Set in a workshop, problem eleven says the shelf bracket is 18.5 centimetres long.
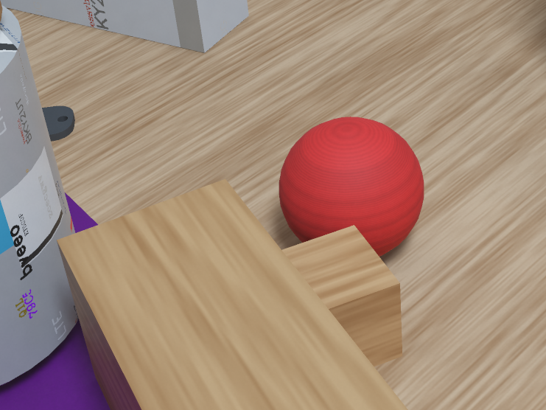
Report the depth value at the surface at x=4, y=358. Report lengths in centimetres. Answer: The surface at x=4, y=358 sits about 27.7 centimetres away.
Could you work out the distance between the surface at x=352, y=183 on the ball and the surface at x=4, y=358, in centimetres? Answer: Straight line: 10.5 centimetres.
